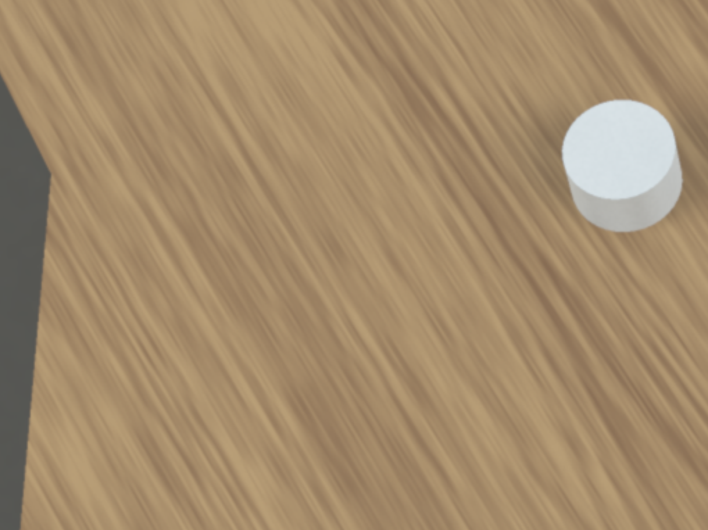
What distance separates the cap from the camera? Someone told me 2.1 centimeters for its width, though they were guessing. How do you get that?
Actual size ≈ 1.9 cm
Endpoints: (568, 179), (677, 152)
Apparent size = √((677 − 568)² + (179 − 152)²) = 112 px
Focal length ≈ 3790 px
Distance = focal length × actual size ÷ apparent size = 3790 × 1.9 ÷ 112 = 64.3 cm
